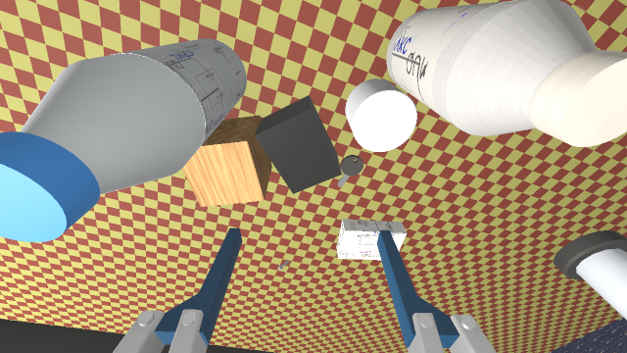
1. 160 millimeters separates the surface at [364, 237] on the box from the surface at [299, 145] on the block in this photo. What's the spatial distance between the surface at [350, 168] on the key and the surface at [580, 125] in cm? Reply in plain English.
Going straight from the surface at [350, 168] on the key to the surface at [580, 125] covers 18.8 cm.
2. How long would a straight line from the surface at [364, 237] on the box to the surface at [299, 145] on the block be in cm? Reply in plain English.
The direct distance between the surface at [364, 237] on the box and the surface at [299, 145] on the block works out to 16 cm.
